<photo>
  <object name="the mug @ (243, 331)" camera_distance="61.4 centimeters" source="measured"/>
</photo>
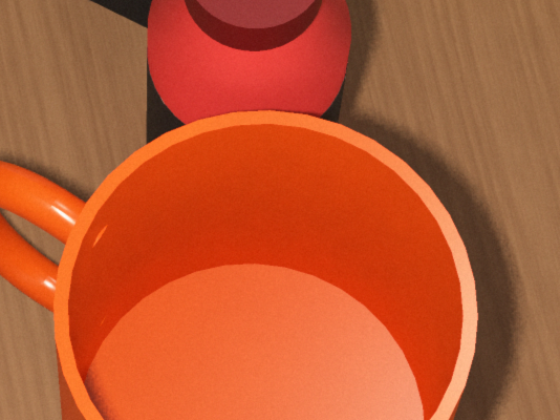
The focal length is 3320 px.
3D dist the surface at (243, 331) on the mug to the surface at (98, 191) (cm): 8
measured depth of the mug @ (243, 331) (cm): 61.4
